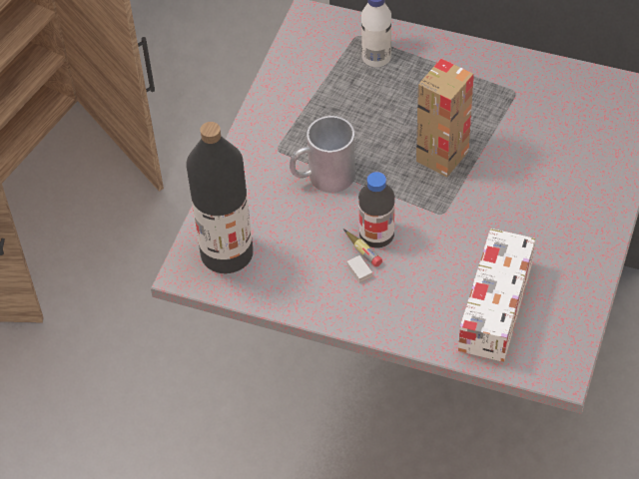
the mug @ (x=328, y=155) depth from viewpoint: 258 centimetres
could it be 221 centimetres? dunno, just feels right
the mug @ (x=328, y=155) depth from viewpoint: 258 centimetres
